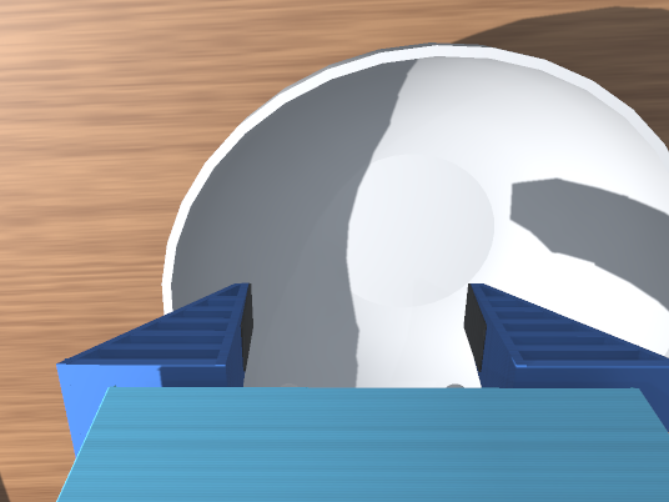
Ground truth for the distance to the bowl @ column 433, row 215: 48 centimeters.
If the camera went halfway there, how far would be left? 24 centimeters.
